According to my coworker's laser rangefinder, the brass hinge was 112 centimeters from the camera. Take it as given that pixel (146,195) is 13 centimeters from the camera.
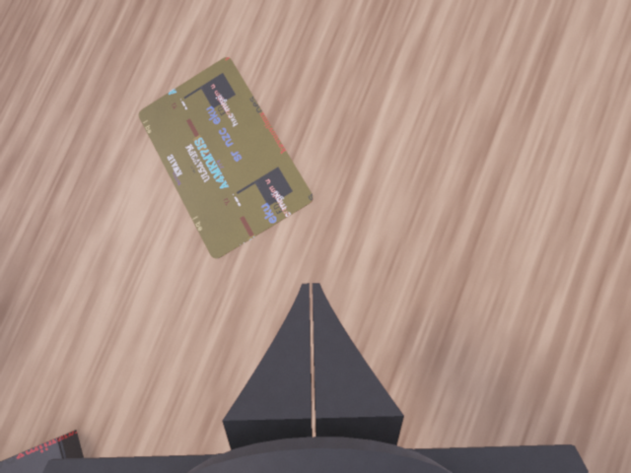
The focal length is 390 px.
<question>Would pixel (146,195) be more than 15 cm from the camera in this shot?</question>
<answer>No.</answer>
